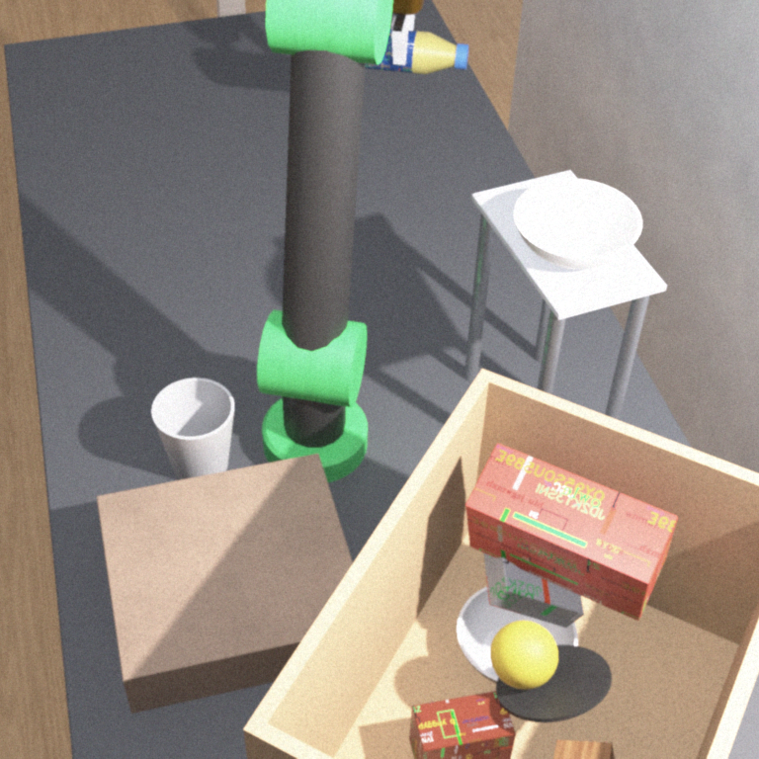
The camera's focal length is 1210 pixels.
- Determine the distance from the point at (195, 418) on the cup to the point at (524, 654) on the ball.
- 461 mm
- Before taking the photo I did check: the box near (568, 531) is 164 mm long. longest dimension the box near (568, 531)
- 164 mm
